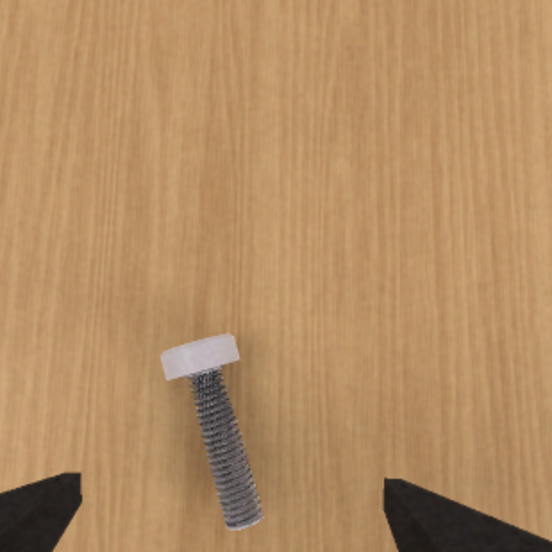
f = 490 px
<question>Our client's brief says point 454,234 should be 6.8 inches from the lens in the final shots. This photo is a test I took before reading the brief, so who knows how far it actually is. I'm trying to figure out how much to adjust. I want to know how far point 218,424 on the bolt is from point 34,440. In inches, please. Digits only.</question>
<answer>3.1</answer>
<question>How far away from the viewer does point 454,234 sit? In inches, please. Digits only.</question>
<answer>9.3</answer>
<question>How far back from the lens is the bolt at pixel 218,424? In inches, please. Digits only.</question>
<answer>7.2</answer>
